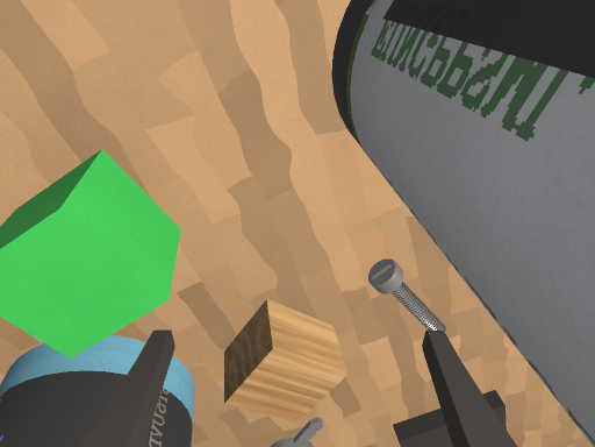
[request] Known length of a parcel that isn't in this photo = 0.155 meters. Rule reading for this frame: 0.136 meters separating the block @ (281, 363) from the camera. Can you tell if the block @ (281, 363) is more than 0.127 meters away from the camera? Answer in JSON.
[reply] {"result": true}
